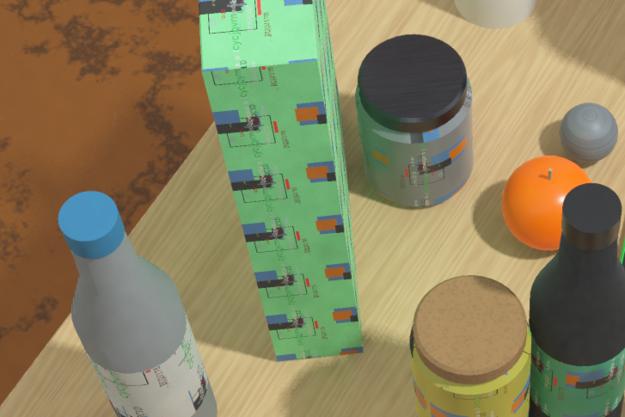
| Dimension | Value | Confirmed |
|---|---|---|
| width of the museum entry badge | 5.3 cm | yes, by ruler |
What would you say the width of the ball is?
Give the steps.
Distance from the camera ≈ 109.4 cm
Edges: (559, 132), (617, 132)
Size in the image = 617 − 559 = 58 px
Focal length ≈ 1650 px
True size = distance from the camera × size in the image / focal length = 109.4 × 58 / 1650 = 3.8 cm
